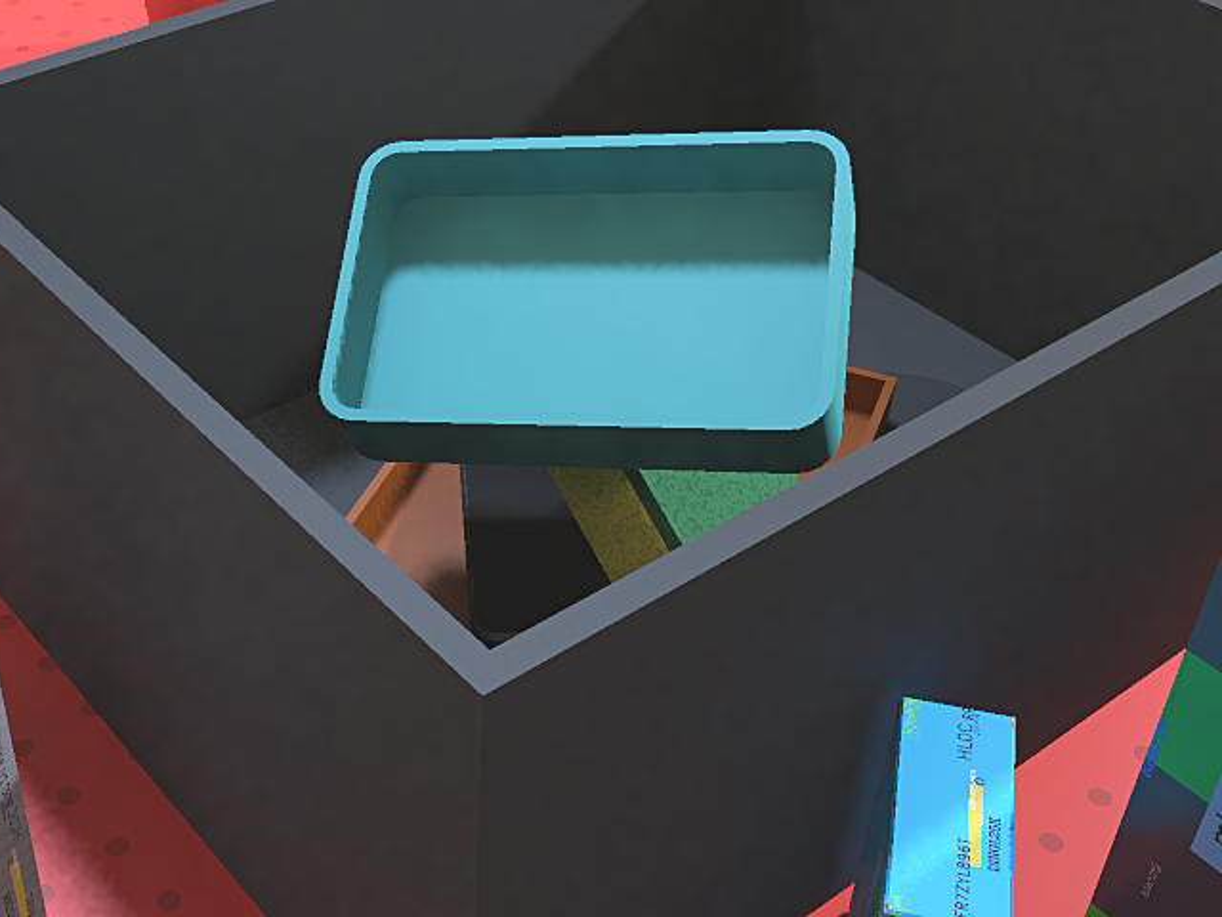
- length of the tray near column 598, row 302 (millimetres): 149
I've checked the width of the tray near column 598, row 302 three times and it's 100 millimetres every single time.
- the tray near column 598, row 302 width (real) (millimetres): 100
